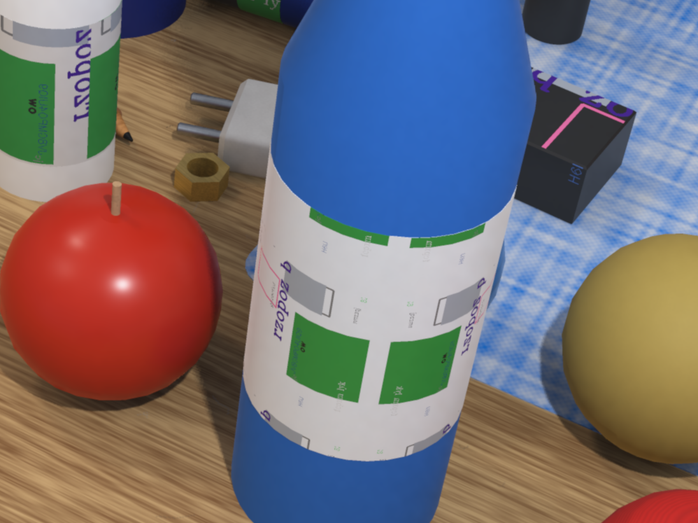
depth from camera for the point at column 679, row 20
69.4 cm
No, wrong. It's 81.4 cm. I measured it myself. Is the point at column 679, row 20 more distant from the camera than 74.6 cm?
yes
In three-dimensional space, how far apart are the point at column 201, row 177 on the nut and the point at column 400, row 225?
22.6 cm
